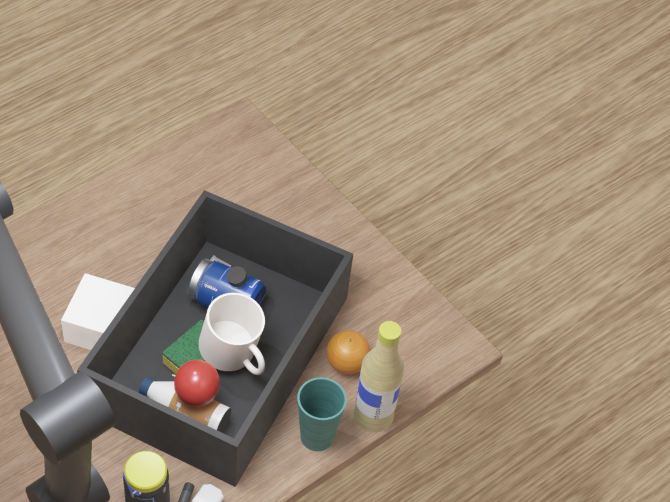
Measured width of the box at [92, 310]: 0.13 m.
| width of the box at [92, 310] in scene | 0.13 m |
